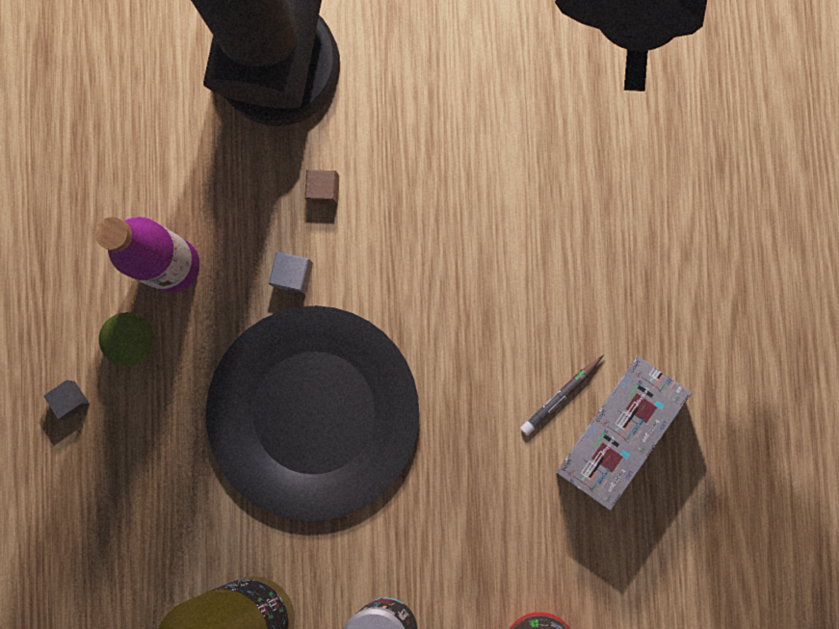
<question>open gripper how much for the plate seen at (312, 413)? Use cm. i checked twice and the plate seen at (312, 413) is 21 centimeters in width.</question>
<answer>21 cm.</answer>
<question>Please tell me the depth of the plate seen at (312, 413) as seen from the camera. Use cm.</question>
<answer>Around 148 cm.</answer>
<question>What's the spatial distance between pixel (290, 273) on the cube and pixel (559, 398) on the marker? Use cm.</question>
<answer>Around 29 cm.</answer>
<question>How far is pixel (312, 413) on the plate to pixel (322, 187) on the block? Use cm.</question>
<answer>Around 22 cm.</answer>
